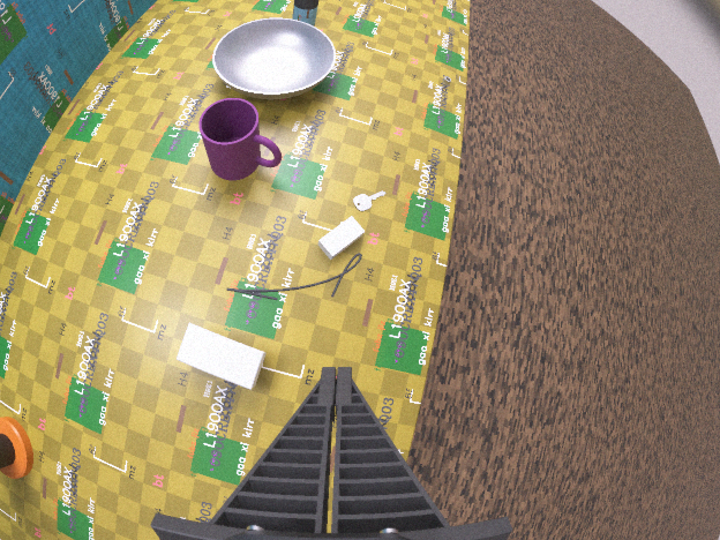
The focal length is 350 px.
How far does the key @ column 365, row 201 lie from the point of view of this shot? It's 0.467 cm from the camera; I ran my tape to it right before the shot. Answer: 0.467 cm can't be right. It looks like about 0.467m.
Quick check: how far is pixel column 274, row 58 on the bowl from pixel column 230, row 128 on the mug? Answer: About 0.183m, straight-line.
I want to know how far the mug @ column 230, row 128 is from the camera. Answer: Looks like 0.425m.
